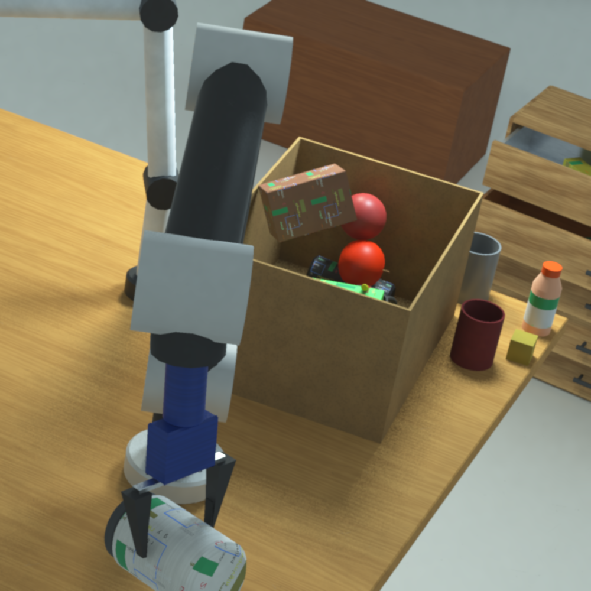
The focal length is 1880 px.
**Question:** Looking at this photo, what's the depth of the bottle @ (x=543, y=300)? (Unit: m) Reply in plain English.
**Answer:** The bottle @ (x=543, y=300) has a depth from the camera of 2.91 m.

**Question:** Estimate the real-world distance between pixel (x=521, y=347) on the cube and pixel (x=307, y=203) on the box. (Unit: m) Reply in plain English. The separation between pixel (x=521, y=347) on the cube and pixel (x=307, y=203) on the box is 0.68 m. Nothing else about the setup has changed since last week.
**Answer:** Taking depth into account, pixel (x=521, y=347) on the cube and pixel (x=307, y=203) on the box are 0.68 m apart.

